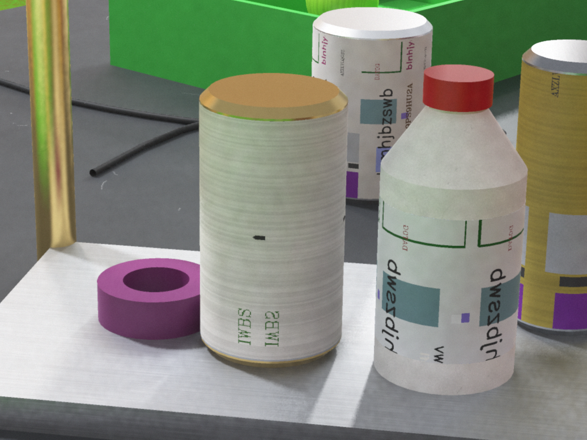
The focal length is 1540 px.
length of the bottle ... 14.4 cm
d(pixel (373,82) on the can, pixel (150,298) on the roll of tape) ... 26.3 cm
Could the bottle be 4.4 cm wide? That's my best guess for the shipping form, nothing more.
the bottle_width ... 6.3 cm
